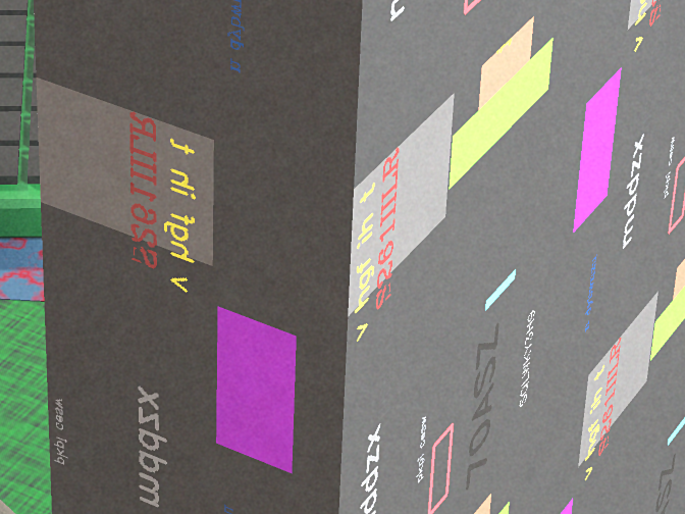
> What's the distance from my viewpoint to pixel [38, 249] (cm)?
About 80.3 cm.
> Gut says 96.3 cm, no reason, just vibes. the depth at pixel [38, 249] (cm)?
About 80.3 cm.
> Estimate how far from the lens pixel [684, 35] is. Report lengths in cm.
About 49 cm.
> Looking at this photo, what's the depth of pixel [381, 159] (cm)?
About 38.6 cm.
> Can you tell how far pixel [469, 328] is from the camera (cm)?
About 44 cm.
